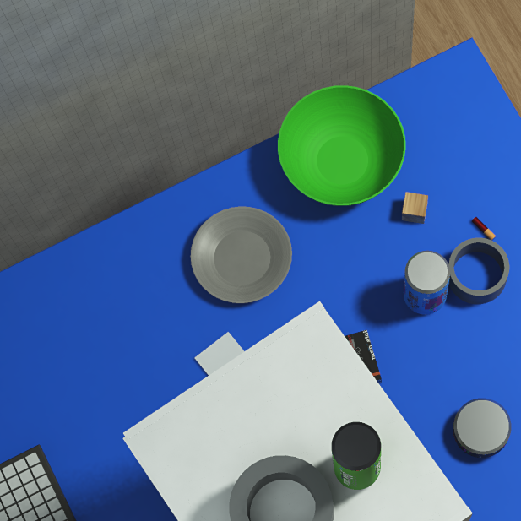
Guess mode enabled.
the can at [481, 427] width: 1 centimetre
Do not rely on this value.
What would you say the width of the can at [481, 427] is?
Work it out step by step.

Distance ≈ 233.7 cm
Edge pixels: (454, 418), (508, 436)
Span in pixels = sqrt((508 - 454)^2 + (436 - 418)^2) = 57 px
Focal length ≈ 1590 px
Actual span = distance * span in pixels / focal length = 233.7 * 57 / 1590 = 8.4 cm
